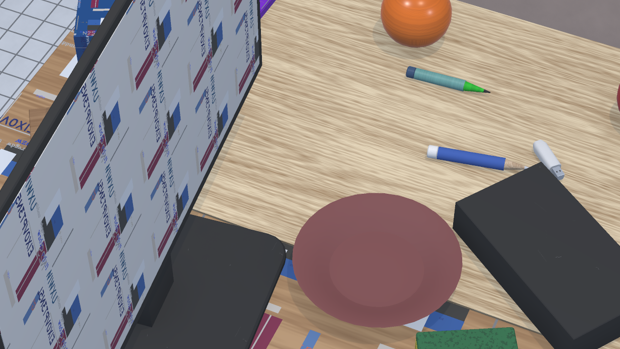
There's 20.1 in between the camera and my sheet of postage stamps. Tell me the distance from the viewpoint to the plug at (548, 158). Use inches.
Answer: 57.1 in
